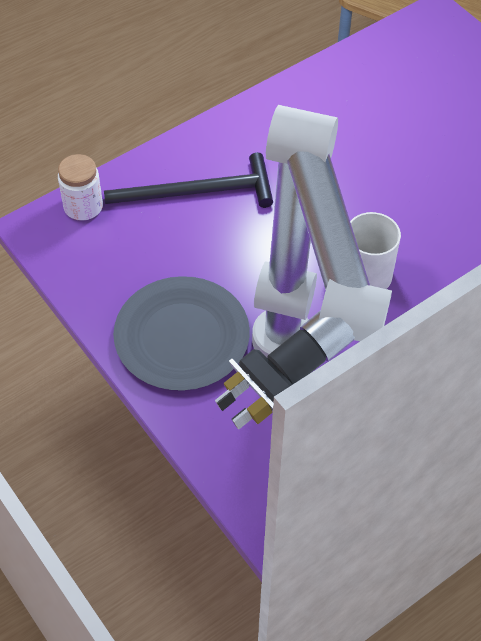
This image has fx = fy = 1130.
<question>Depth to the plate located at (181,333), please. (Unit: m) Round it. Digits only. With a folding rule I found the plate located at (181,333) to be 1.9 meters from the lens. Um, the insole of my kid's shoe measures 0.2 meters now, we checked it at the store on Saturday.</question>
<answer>1.9</answer>
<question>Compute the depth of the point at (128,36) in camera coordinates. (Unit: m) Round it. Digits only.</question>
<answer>3.3</answer>
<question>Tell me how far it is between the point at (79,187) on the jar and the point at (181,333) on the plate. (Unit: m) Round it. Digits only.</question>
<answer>0.3</answer>
